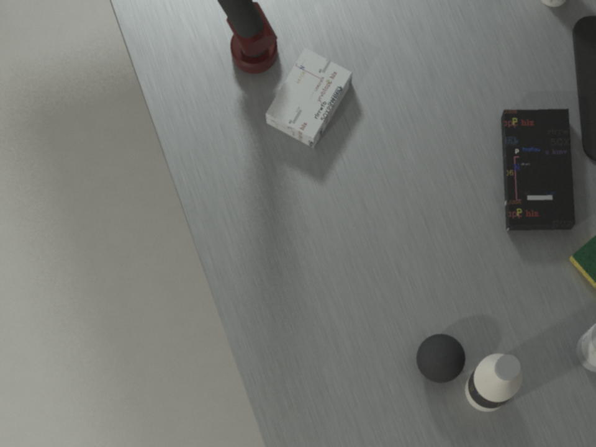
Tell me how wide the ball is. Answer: About 0.07 metres.
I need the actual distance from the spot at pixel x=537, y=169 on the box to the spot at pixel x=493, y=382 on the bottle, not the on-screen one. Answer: About 0.36 metres.
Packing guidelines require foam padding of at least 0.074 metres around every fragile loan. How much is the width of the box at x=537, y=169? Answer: About 0.09 metres.
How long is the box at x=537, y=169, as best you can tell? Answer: About 0.17 metres.
